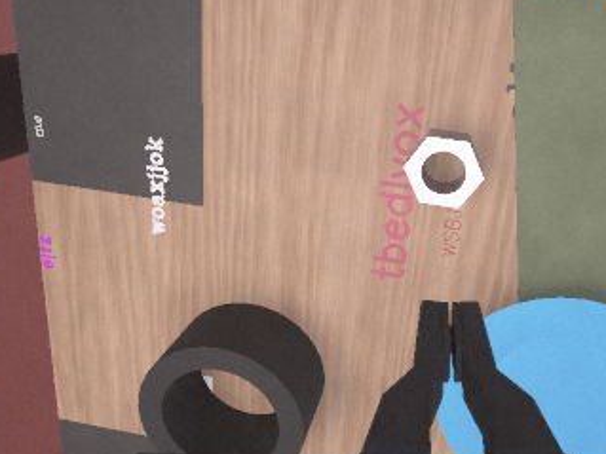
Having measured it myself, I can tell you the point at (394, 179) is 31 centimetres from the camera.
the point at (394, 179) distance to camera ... 31 centimetres.
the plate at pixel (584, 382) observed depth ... 32 centimetres.
